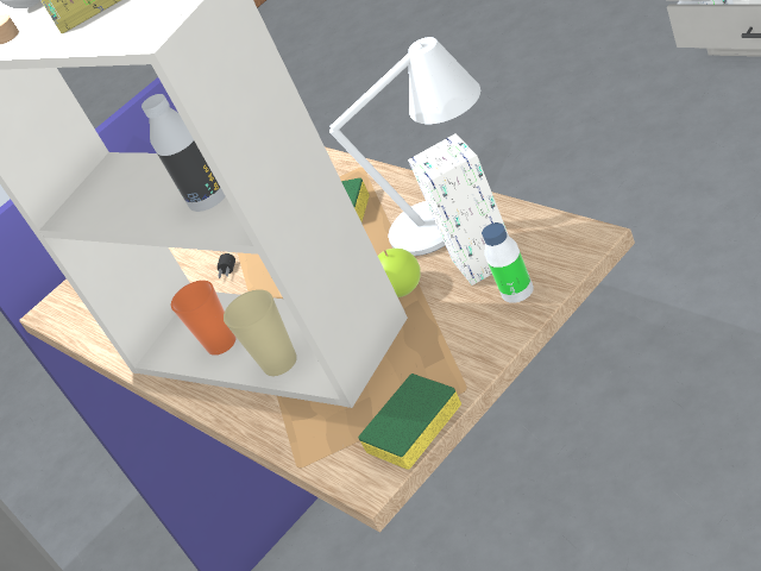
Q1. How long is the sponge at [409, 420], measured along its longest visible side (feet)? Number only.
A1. 0.4

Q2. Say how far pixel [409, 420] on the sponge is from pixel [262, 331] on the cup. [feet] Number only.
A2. 0.8

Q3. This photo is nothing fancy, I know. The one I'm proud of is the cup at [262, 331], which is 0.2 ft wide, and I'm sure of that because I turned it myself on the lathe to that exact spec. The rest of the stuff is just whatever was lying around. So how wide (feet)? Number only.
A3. 0.2

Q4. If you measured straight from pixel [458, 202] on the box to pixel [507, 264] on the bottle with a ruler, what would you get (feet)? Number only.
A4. 0.3

